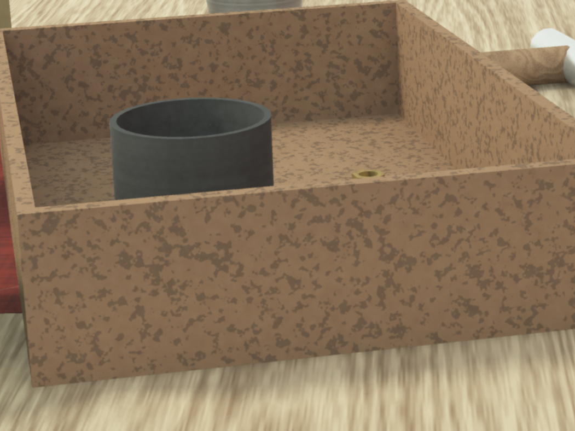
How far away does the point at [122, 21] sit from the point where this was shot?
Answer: 104.5 centimeters.
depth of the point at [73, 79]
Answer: 104.8 centimeters.
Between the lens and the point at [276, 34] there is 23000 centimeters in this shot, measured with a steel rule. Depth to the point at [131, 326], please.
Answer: 70.4 centimeters.
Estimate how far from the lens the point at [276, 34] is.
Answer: 23000 centimeters can't be right. It looks like about 106.4 centimeters.
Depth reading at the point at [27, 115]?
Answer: 104.9 centimeters.
